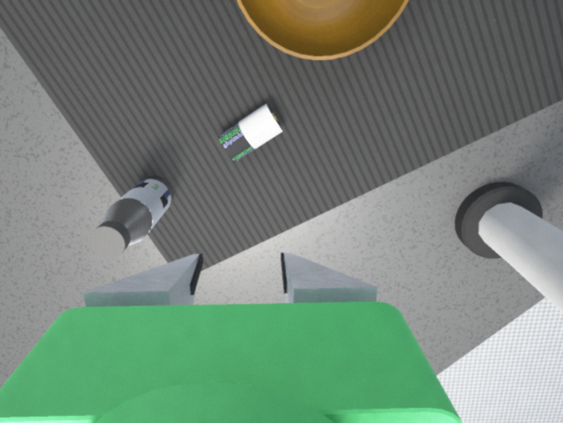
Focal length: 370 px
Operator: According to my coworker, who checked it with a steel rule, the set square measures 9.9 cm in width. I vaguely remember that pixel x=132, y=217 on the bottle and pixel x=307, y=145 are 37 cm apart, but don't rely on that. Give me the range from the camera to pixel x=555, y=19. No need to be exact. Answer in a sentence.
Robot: Pixel x=555, y=19 is at a depth of 37 cm.
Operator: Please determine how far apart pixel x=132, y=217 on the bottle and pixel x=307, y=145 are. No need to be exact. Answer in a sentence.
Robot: Pixel x=132, y=217 on the bottle and pixel x=307, y=145 are 20 cm apart.
